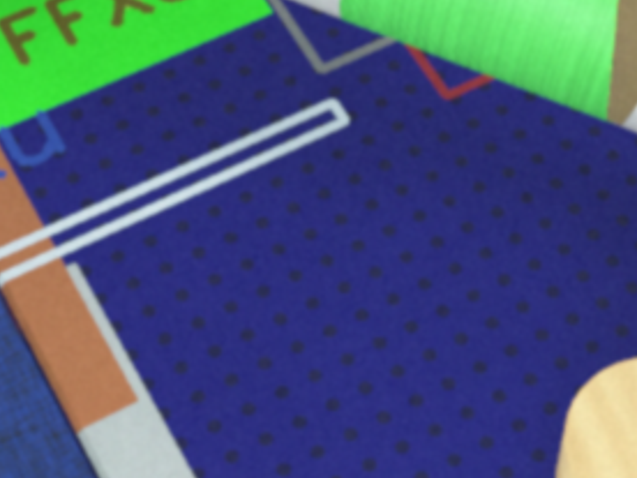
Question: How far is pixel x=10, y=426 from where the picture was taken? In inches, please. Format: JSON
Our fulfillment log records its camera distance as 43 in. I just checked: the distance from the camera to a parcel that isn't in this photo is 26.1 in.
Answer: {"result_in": 43}

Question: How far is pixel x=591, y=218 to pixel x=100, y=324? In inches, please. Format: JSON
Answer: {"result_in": 4.9}

